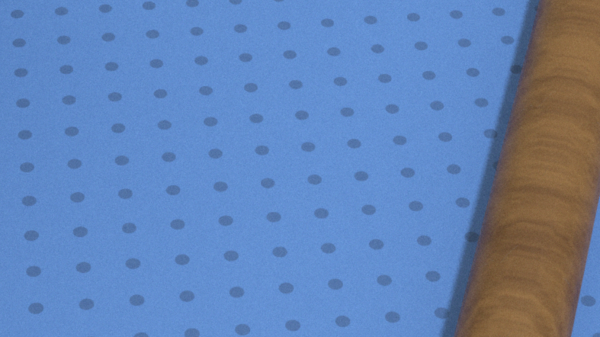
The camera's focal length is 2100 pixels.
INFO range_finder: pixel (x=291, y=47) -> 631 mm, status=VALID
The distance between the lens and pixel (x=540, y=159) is 557 mm.
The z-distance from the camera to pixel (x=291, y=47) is 631 mm.
